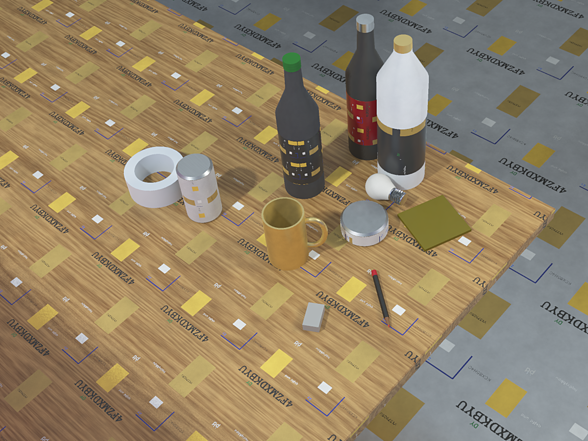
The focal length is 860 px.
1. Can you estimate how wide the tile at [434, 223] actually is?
0.1m.
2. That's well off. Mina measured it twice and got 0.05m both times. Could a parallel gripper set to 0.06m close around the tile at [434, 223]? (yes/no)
Yes.
